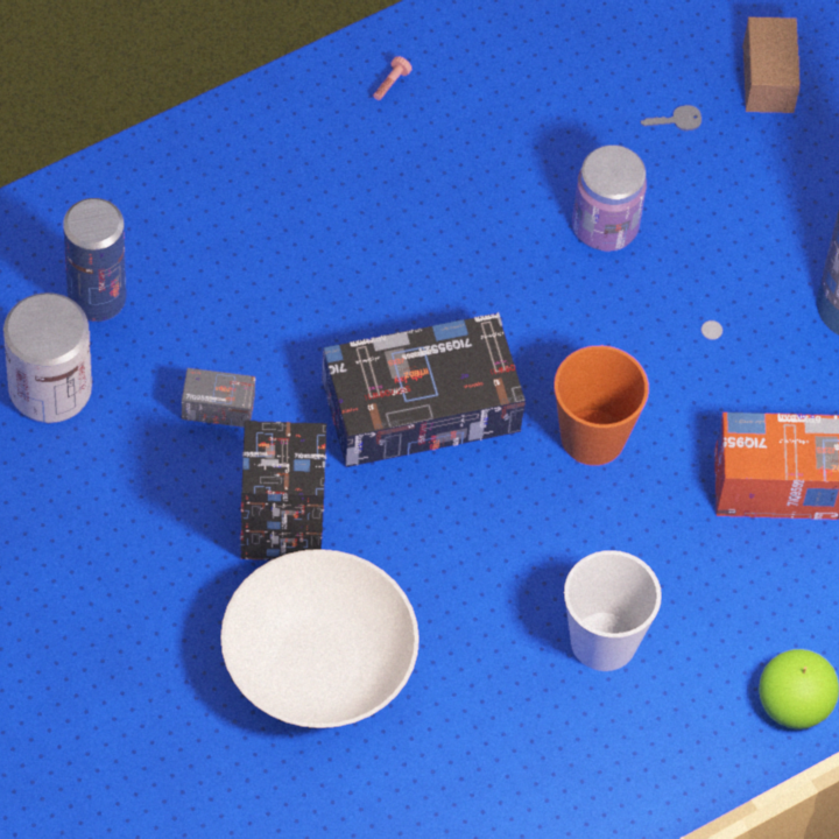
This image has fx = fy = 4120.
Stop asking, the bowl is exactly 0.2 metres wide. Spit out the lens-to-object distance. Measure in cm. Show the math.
Actual span ≈ 20.0 cm (your figure)
Endpoints: (221, 639), (417, 639)
Span in the image = 417 - 221 = 196 px
Depth = focal length · actual span / span in the image = 4120 · 20.0 / 196 = 420.4 cm
